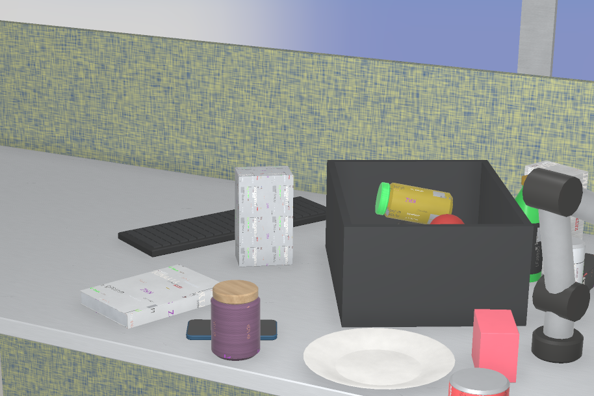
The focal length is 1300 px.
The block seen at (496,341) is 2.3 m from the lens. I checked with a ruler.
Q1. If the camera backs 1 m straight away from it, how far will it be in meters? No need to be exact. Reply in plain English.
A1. That would be 3.3 m.

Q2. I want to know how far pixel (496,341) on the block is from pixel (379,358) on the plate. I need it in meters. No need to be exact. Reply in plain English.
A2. Between pixel (496,341) on the block and pixel (379,358) on the plate, the distance is 0.2 m.

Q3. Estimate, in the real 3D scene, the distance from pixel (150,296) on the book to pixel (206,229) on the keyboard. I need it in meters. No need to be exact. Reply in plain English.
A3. The Euclidean distance from pixel (150,296) on the book to pixel (206,229) on the keyboard measures 0.5 m.

